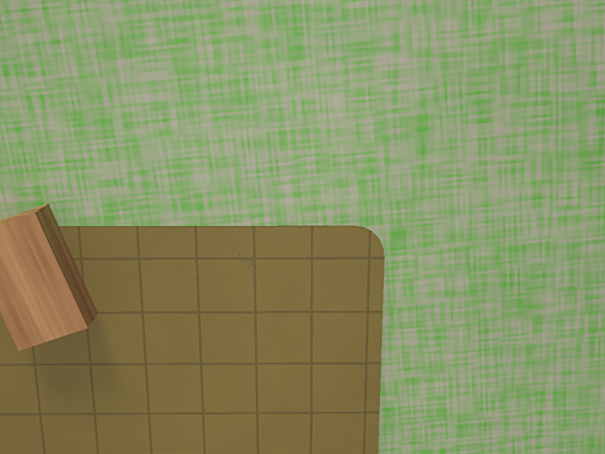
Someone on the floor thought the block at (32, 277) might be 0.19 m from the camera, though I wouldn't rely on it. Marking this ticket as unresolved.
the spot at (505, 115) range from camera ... 0.227 m
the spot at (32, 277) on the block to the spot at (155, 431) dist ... 0.073 m
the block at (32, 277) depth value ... 0.224 m
